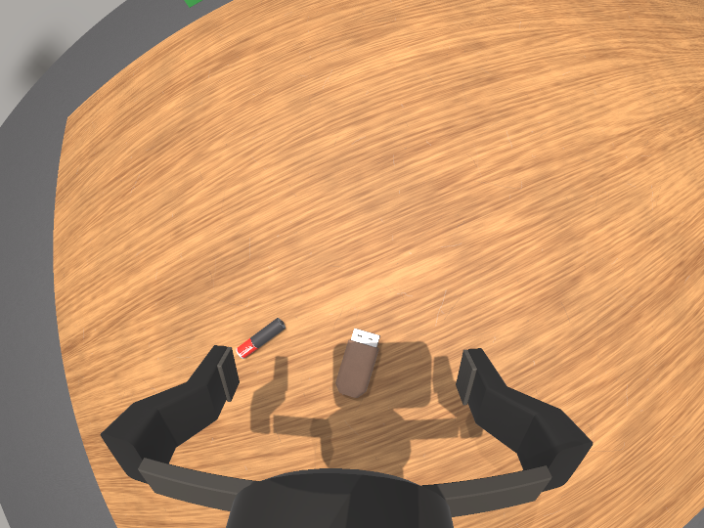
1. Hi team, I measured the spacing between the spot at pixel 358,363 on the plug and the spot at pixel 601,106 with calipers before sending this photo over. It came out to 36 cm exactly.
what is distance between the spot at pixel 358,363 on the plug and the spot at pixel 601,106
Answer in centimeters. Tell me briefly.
Using the given value, 36 cm.
